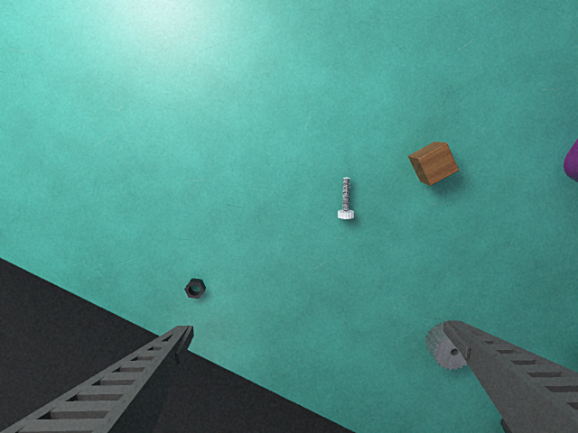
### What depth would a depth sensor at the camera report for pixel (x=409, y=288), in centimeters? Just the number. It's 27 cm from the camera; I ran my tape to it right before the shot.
27

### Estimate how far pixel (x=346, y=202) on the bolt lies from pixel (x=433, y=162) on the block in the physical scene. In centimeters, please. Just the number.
6.1

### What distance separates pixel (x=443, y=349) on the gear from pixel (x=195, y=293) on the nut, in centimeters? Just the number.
18.7

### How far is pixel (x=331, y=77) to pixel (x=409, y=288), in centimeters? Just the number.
16.2

